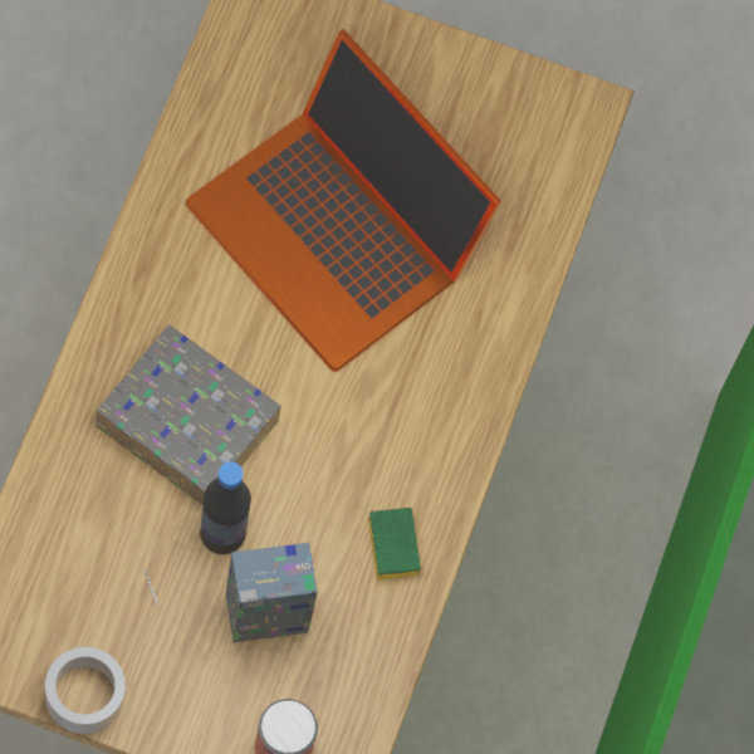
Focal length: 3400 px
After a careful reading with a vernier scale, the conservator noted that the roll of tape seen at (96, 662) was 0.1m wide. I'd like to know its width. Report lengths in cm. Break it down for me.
True size ≈ 10.0 cm (your figure)
Answer: 10.0 cm
